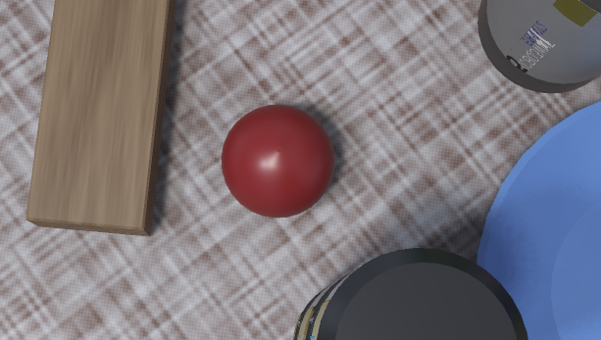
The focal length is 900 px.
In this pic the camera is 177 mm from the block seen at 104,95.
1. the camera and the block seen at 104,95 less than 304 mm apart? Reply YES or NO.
YES
